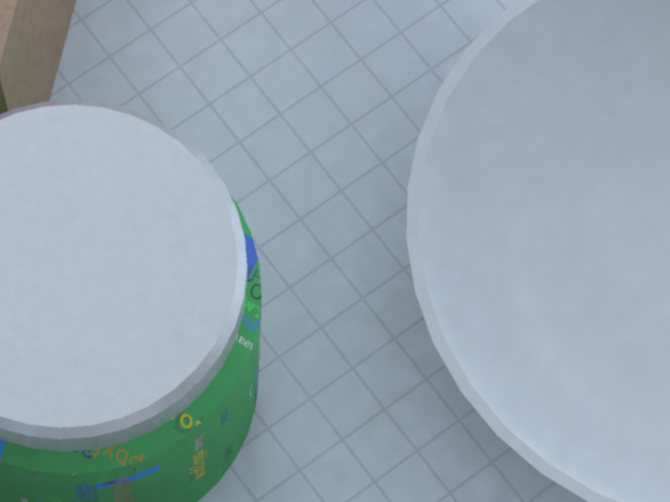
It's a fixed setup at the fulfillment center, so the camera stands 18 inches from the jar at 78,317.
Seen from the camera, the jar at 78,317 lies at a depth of 18 inches.
